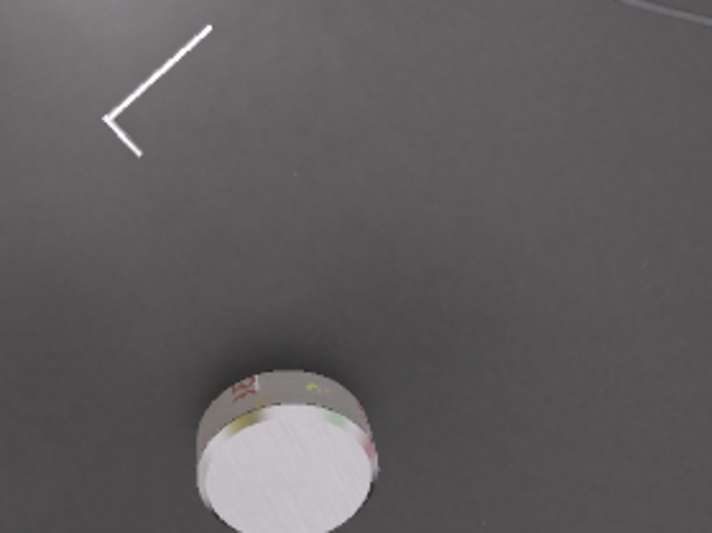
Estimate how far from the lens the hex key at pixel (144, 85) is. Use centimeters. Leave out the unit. 32
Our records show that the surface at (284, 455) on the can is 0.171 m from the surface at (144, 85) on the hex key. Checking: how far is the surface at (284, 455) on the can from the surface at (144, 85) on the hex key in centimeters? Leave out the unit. 17.1
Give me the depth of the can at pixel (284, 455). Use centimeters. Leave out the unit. 37.4
